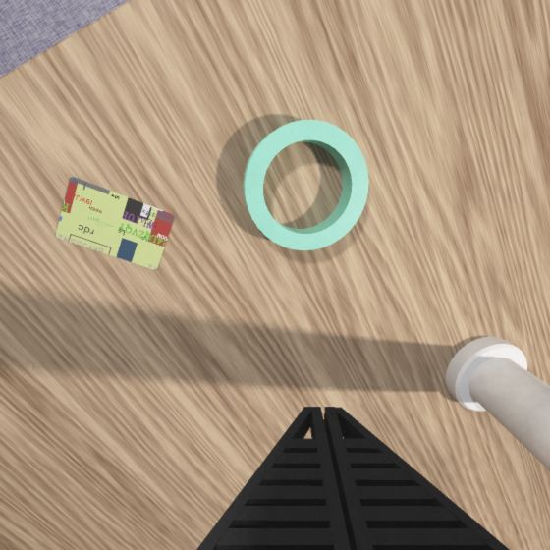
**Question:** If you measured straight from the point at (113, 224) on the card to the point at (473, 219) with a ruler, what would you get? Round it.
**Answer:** 0.34 metres

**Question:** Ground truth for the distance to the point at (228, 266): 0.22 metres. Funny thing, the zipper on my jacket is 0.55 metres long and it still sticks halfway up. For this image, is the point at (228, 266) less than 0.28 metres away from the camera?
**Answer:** Yes

